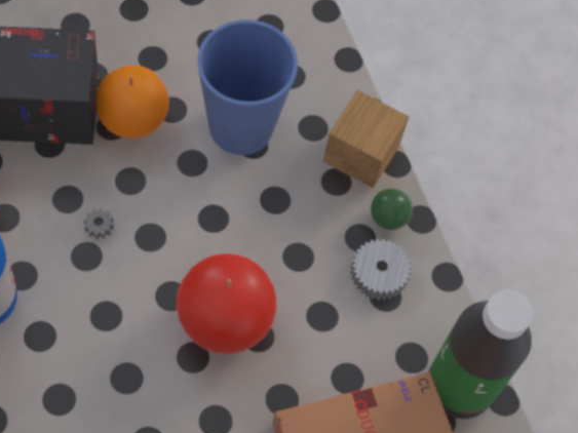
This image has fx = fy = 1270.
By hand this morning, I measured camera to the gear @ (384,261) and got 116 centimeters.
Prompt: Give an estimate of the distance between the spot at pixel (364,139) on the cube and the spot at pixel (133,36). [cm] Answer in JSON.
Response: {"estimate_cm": 26}

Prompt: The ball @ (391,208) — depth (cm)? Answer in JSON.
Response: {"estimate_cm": 116}

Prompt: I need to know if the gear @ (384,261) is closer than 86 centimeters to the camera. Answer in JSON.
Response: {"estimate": false}

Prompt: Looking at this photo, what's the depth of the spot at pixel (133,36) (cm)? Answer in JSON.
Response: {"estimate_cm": 126}

